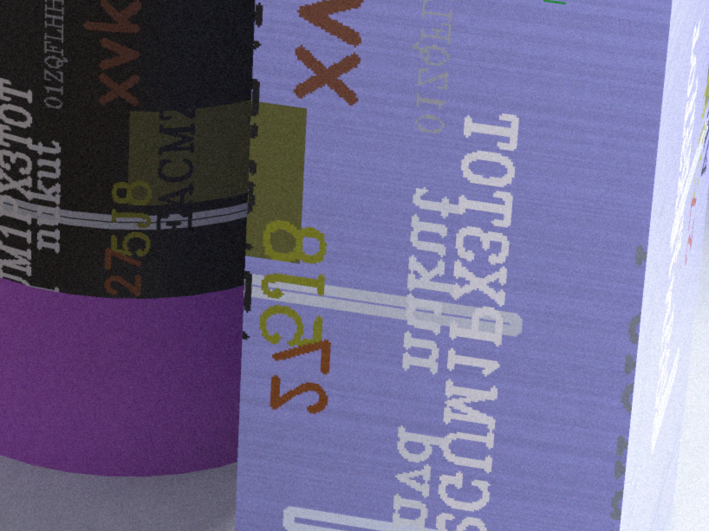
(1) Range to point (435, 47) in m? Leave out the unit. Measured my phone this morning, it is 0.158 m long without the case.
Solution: 0.564
